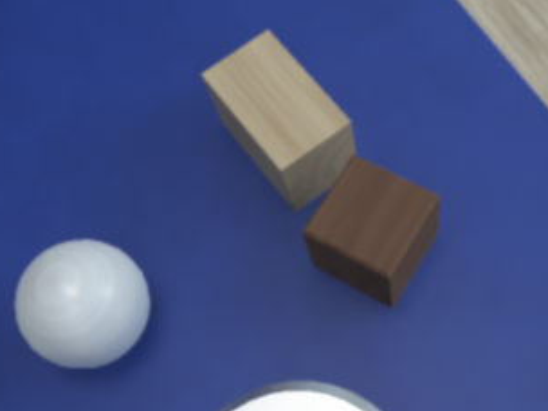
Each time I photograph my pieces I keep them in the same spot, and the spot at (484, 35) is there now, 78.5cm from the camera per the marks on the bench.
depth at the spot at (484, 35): 78.5cm
